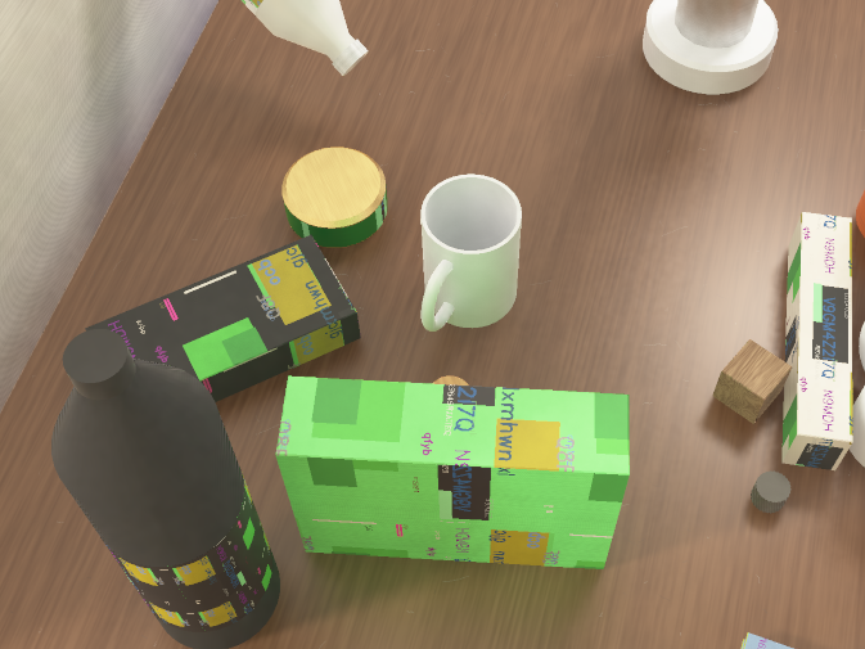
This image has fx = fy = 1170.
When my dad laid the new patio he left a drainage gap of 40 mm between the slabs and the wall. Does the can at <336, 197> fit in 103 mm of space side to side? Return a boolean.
True

